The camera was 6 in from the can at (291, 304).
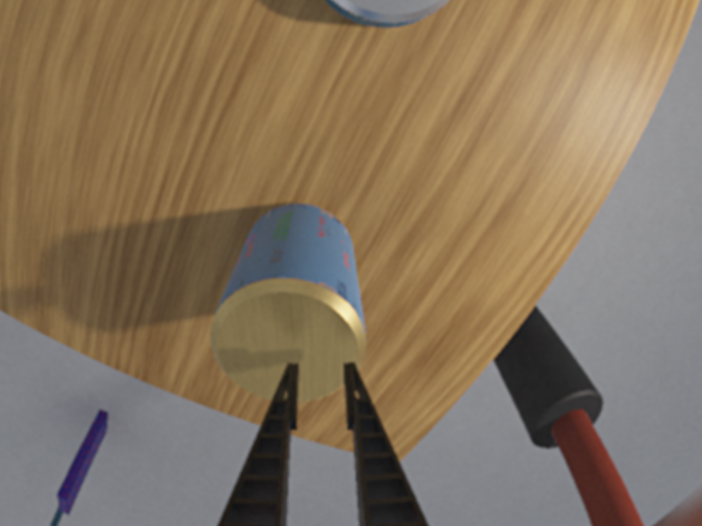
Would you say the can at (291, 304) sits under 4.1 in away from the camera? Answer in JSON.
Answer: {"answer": false}
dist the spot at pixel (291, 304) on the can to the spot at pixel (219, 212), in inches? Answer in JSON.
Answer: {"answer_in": 4.4}
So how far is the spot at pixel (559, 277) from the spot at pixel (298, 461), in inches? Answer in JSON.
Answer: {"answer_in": 46.1}
